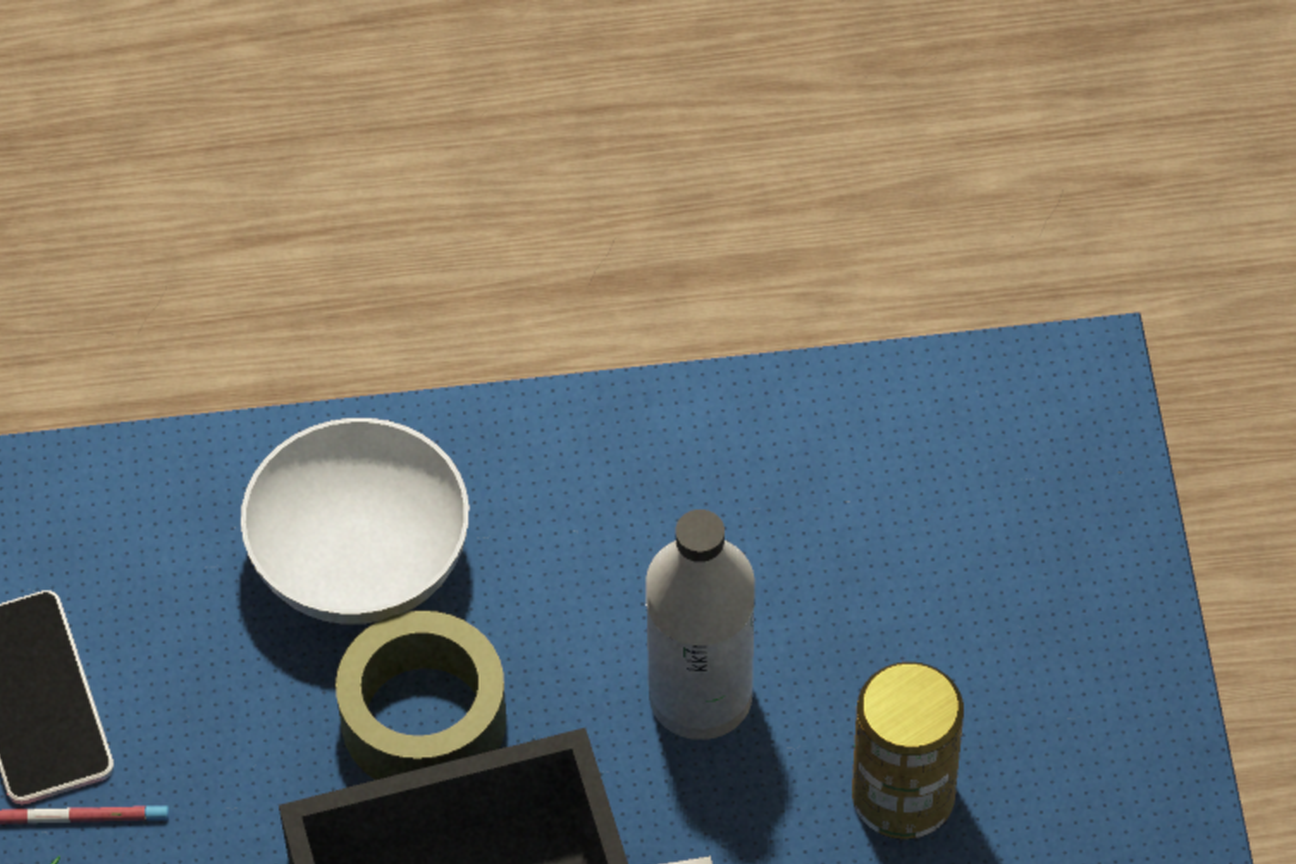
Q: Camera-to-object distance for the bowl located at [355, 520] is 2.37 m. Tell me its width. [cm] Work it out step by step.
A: Depth = 237.0 cm (as stated)
Edge pixels: (241, 521), (467, 521)
Apparent span = 467 - 241 = 226 px
Focal length ≈ 4520 px
Real span = depth × apparent span / focal length = 237.0 × 226 / 4520 = 11.8 cm
